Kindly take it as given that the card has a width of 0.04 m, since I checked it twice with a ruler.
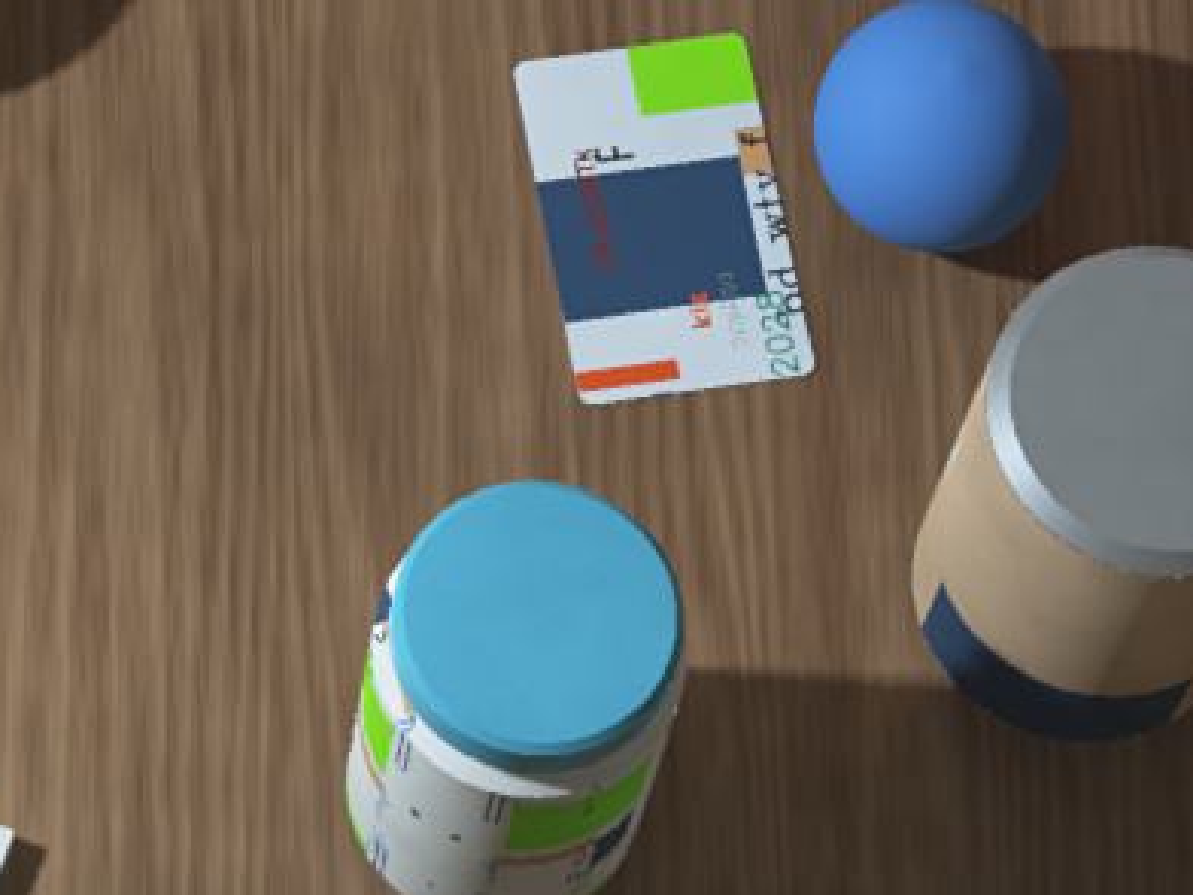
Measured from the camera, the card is 1.03 m away.
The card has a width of 0.04 m.
